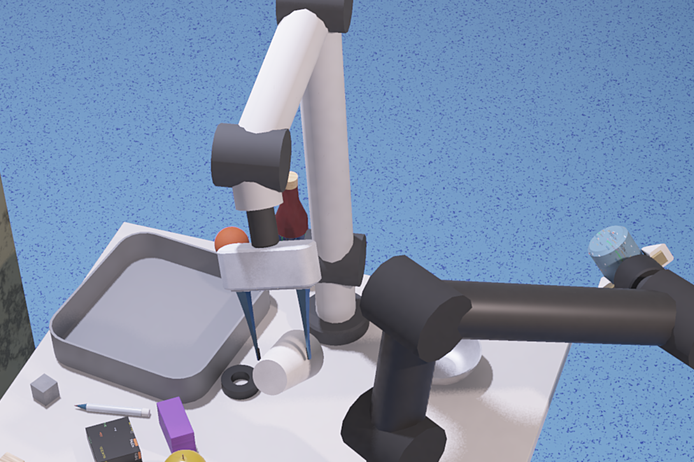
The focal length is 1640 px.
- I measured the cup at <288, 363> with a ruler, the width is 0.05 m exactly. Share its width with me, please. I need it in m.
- 0.05 m.
